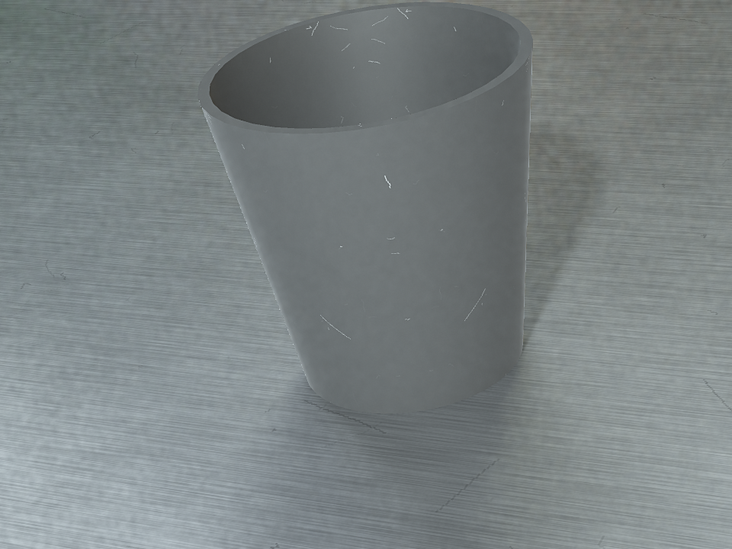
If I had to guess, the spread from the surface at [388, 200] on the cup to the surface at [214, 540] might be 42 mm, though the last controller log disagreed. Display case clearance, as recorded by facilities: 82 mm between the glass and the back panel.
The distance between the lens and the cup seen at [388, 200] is 447 mm.
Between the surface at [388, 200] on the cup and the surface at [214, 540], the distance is 90 mm.
